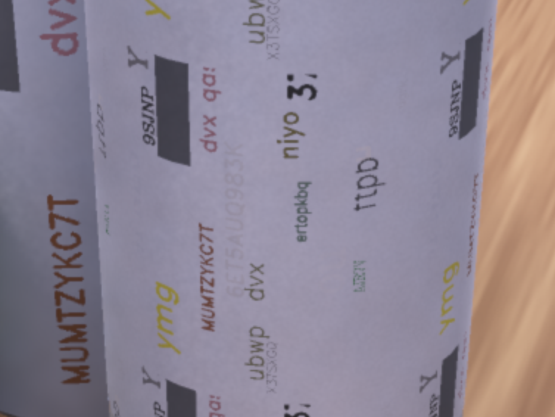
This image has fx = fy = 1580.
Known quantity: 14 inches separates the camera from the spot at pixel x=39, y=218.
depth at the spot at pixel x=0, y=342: 15 inches
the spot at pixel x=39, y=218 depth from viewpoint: 14 inches
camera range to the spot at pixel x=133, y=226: 11 inches
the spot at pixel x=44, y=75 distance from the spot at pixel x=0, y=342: 3 inches
